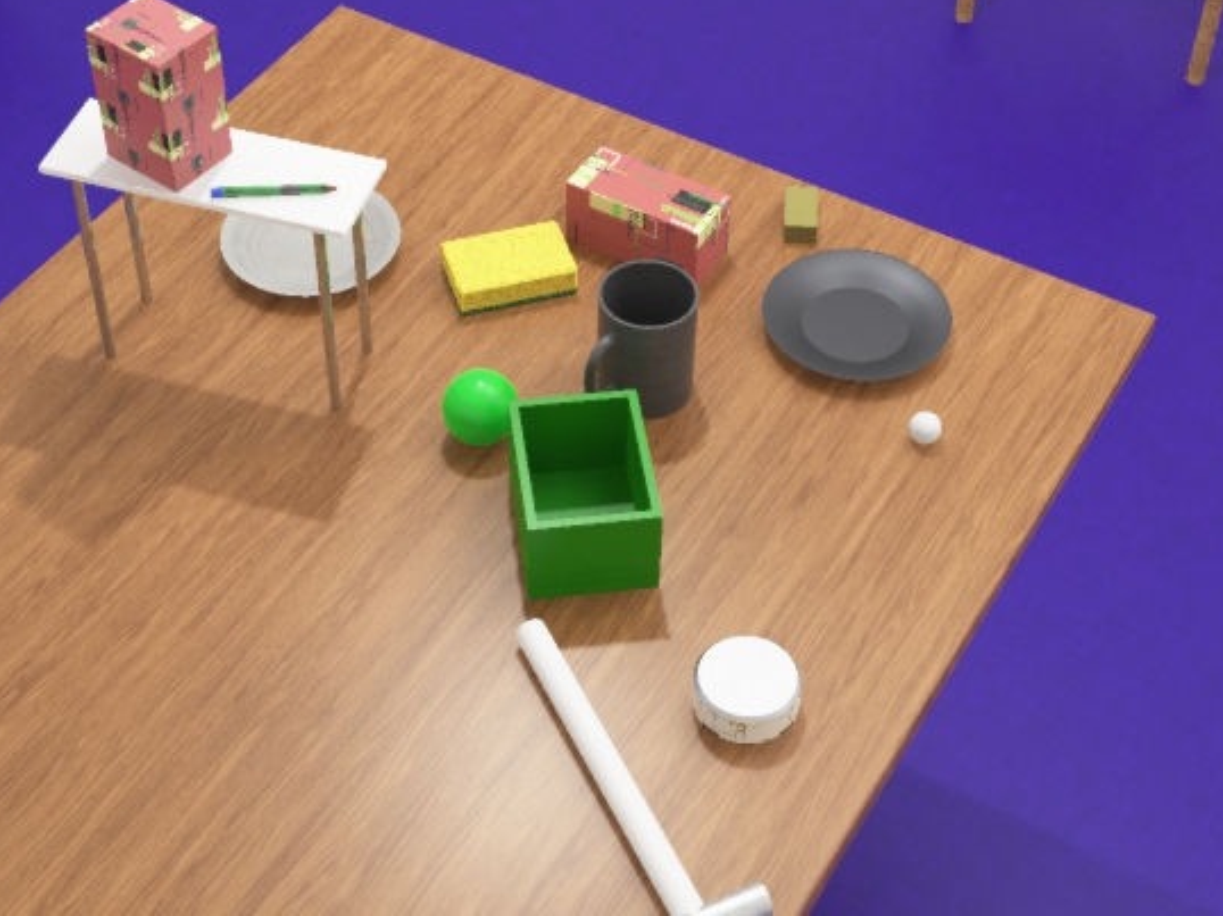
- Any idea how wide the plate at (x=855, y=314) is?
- 0.17 m.
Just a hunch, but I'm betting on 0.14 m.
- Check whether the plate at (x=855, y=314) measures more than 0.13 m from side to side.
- Yes.
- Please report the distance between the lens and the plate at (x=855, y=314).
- 2.07 m.
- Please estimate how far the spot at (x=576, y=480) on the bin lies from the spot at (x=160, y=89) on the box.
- 0.48 m.
